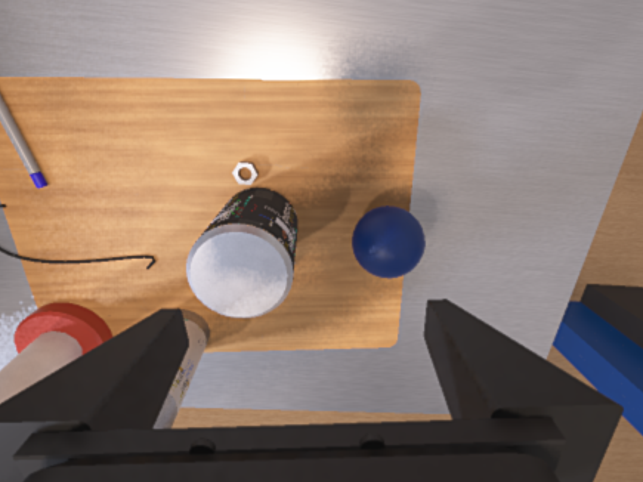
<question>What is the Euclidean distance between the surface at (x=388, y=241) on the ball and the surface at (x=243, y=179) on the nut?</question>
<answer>14.3 centimetres</answer>
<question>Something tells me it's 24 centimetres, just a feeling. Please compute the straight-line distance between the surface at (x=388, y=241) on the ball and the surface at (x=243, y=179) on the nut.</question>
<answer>14.3 centimetres</answer>
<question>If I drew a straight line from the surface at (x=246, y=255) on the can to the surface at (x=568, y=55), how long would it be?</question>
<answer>32.1 centimetres</answer>
